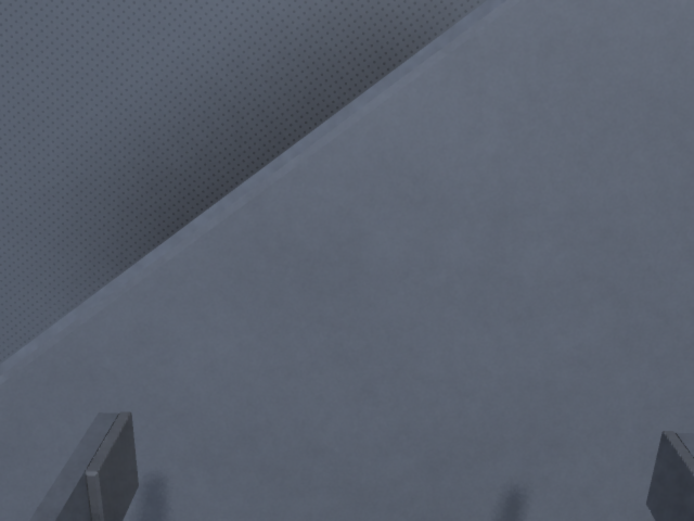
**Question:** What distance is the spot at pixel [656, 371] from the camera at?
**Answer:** About 21.1 centimeters

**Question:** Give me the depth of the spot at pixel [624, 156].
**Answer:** About 18.6 centimeters

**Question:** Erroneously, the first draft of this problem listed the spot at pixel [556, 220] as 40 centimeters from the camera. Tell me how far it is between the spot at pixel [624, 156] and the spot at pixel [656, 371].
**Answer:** About 7 centimeters

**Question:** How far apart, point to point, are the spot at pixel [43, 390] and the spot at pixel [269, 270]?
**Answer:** About 8.4 centimeters

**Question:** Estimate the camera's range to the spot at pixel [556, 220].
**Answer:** About 19.3 centimeters

